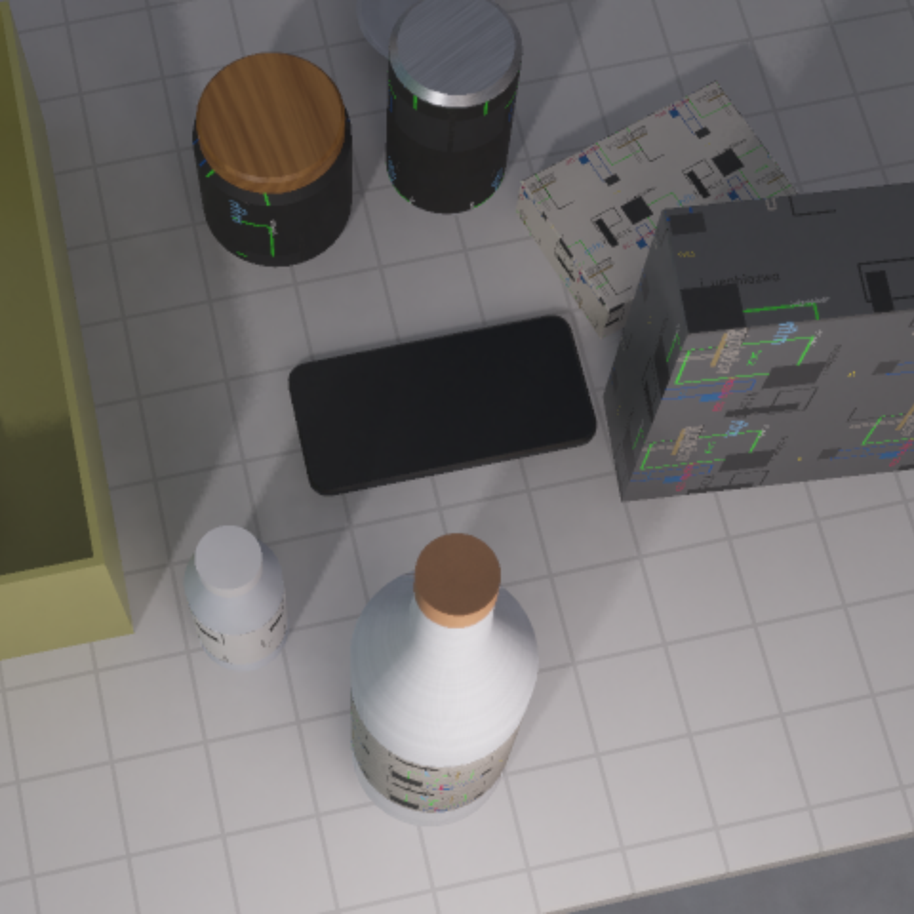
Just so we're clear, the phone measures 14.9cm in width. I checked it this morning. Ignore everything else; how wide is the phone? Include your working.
Physical size = 14.9 cm (given)
Answer: 14.9 cm
